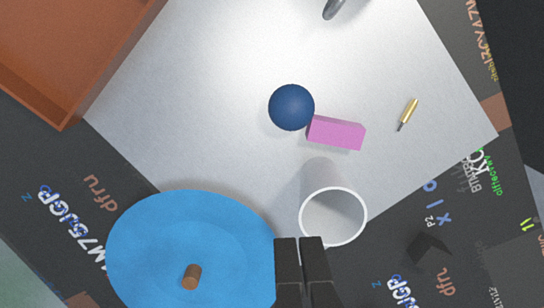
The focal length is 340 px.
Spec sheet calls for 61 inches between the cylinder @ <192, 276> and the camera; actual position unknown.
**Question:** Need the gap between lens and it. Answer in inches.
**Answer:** 19.1

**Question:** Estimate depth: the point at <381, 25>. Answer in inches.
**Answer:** 15.6

